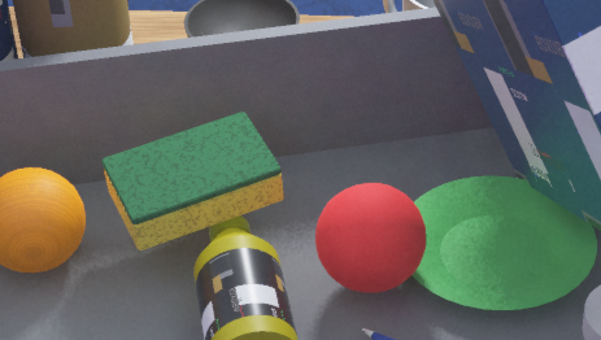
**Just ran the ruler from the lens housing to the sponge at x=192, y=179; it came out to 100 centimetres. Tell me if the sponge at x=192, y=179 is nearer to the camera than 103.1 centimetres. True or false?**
true

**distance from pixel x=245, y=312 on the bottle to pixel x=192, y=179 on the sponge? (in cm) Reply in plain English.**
12 centimetres

